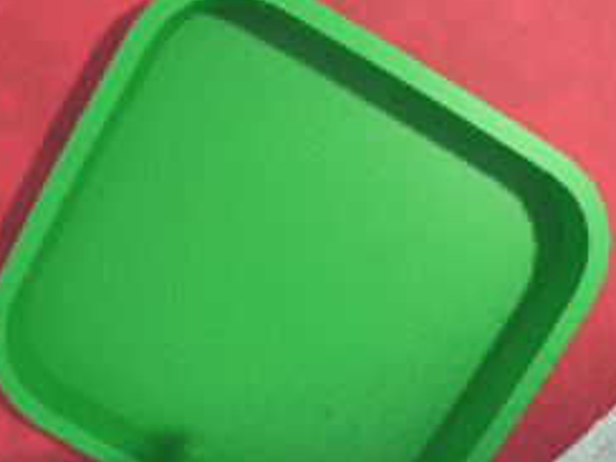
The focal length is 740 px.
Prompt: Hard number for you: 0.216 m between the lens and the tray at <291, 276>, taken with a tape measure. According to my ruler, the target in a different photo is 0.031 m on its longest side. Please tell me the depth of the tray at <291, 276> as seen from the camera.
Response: 0.216 m

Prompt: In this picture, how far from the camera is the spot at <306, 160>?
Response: approximately 0.211 m

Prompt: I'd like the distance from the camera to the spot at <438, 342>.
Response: approximately 0.221 m

